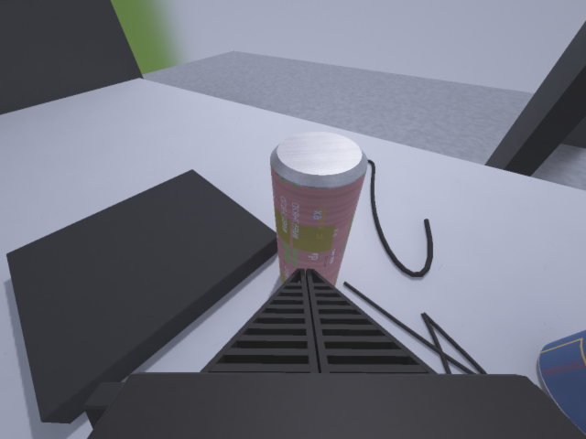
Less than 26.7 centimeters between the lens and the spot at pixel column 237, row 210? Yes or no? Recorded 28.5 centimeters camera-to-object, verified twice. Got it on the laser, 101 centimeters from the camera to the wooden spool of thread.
No.
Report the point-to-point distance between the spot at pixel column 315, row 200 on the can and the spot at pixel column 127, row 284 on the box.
Around 20.4 centimeters.
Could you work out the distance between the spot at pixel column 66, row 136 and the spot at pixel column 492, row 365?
Around 78.3 centimeters.
